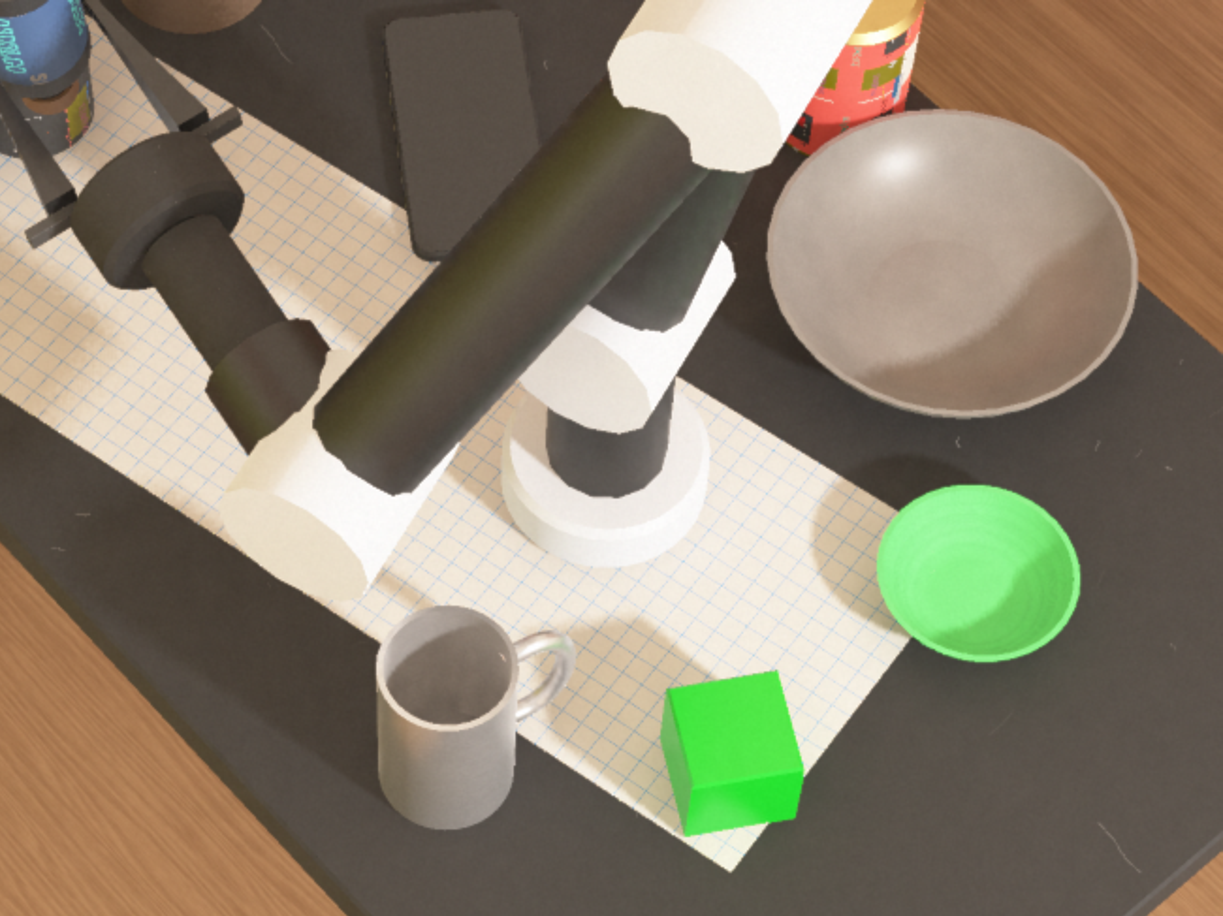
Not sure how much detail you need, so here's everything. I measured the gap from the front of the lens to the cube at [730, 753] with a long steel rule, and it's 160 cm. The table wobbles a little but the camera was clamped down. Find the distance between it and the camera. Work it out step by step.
Depth ≈ 160.0 cm (as stated)
Answer: 160.0 cm
